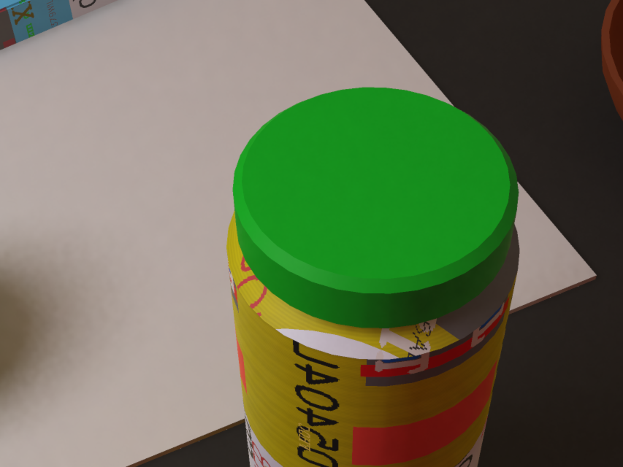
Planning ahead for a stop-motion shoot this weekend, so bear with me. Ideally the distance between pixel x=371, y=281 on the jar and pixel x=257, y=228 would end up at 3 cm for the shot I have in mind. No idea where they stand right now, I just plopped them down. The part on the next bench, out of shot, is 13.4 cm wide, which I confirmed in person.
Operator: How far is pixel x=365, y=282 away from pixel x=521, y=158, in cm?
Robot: 25.3 cm
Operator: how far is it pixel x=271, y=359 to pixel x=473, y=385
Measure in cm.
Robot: 4.5 cm
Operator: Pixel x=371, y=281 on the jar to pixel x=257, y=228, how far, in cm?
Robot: 2.6 cm
